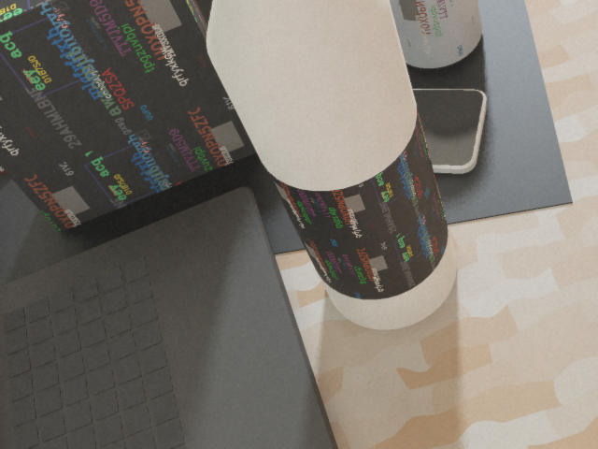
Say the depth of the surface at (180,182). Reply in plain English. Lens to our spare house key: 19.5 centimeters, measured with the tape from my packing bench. 70.9 centimeters or so.
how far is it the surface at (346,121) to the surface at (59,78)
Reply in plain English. Looks like 25.2 centimeters.
